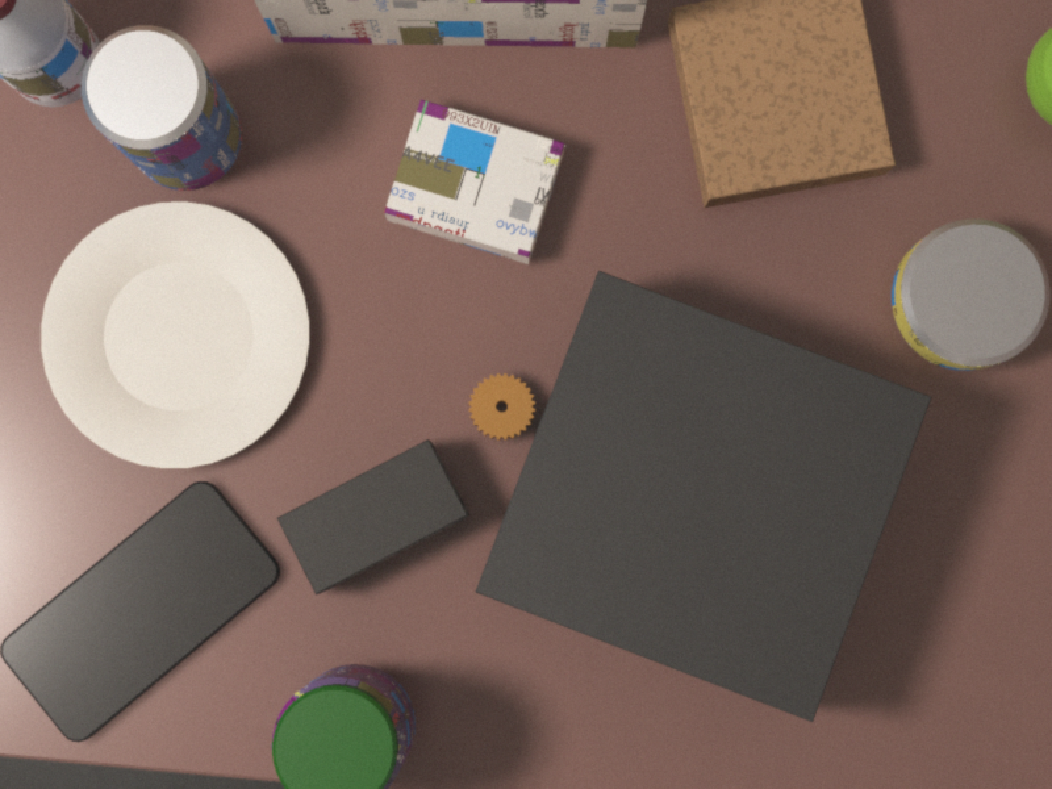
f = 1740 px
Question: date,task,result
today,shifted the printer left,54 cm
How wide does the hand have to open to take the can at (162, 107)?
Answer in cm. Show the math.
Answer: Distance ≈ 91.2 cm
Opposite edges: (120, 150), (205, 66)
Apparent size = √((205 − 120)² + (150 − 66)²) = 120 px
Real size = distance × apparent size ÷ focal length = 91.2 × 120 ÷ 1740 = 6.3 cm
